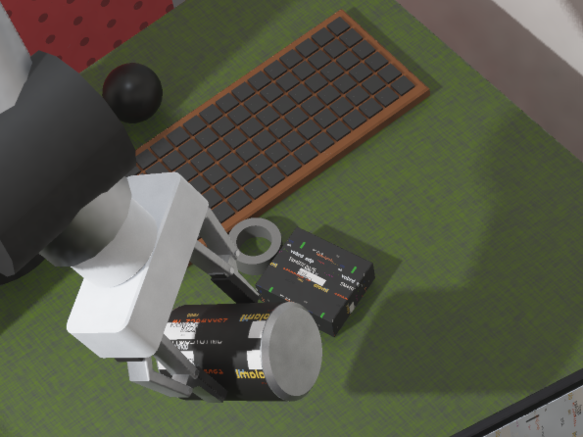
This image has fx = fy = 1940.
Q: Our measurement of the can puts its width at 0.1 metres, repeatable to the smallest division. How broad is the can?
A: The width across the can works out to 0.1 metres.
